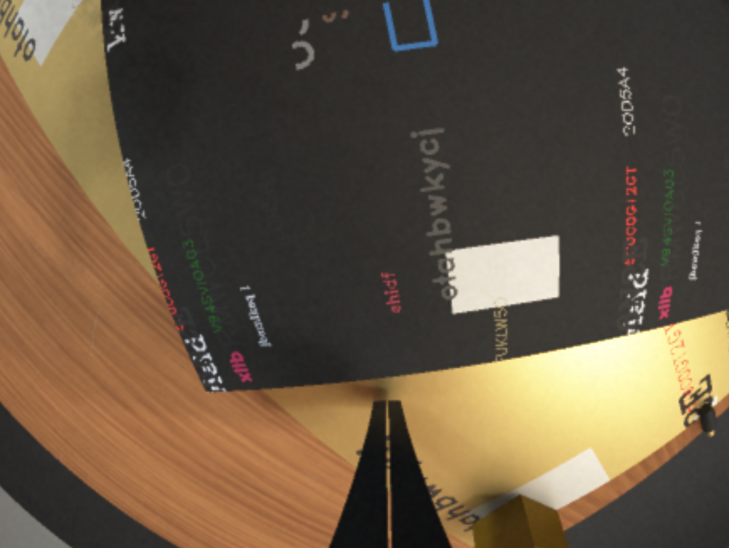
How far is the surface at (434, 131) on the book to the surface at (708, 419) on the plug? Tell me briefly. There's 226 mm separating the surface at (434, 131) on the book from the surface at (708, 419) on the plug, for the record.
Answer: The answer is 226 mm.
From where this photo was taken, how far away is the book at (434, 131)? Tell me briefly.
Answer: The depth is 100 mm.
